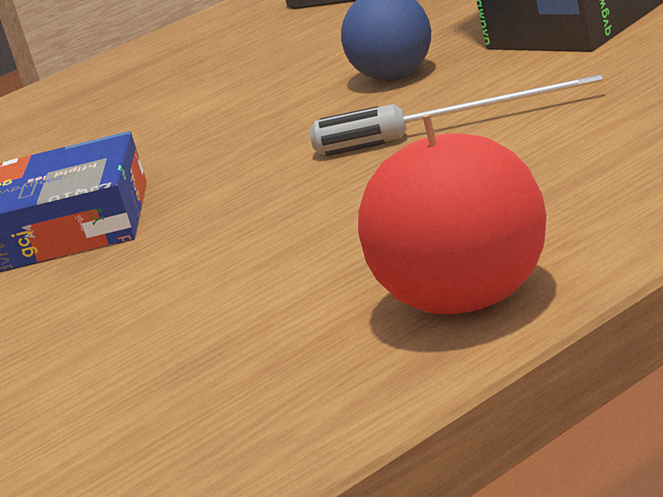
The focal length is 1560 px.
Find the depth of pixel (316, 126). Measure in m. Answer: 0.663 m
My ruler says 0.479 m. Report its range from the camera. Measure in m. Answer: 0.479 m
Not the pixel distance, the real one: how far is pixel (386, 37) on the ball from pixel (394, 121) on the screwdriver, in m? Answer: 0.053 m
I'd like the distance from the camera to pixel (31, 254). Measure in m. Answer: 0.46 m
